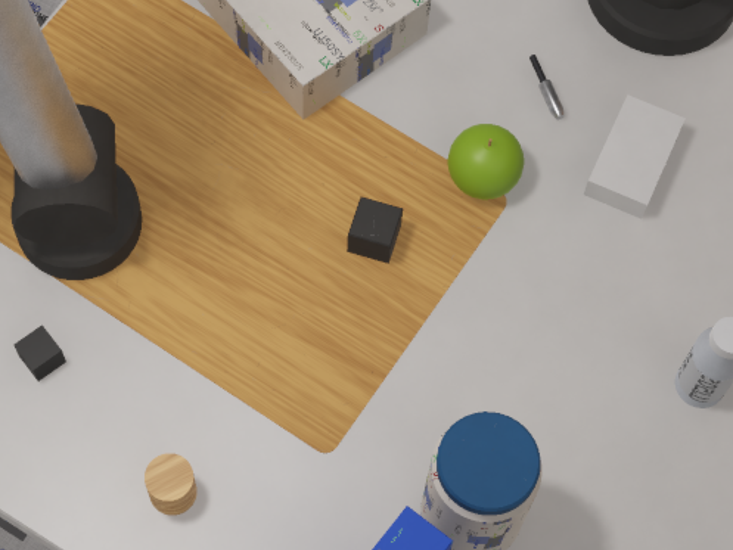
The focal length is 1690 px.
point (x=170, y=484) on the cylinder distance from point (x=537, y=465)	0.29m
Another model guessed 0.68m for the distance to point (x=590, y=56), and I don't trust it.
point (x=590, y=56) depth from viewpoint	1.53m
